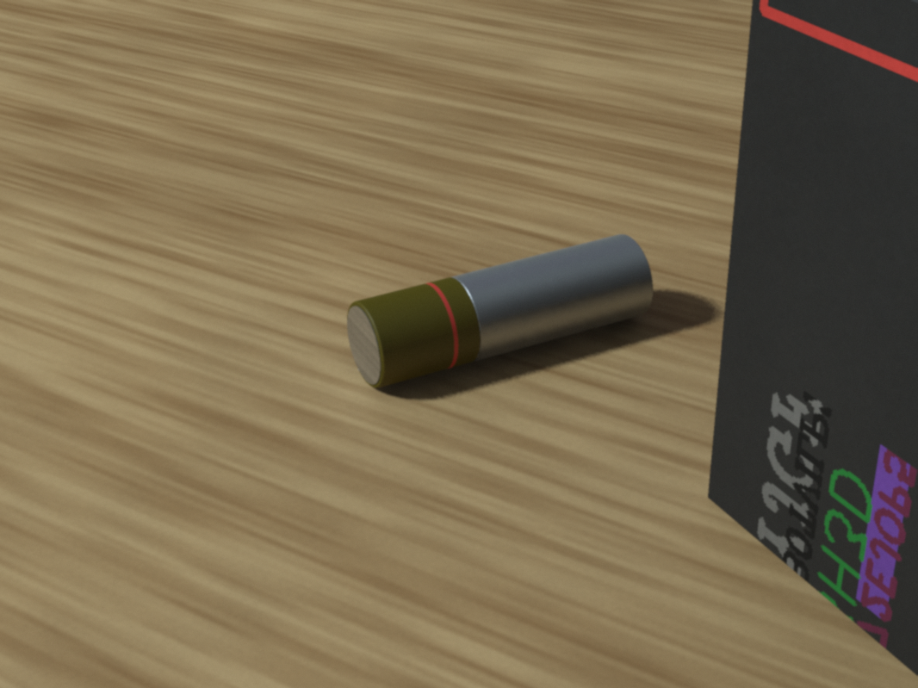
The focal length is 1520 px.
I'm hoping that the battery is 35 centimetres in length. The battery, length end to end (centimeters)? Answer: 5.2 centimetres
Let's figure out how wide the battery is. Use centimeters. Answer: 1.4 centimetres
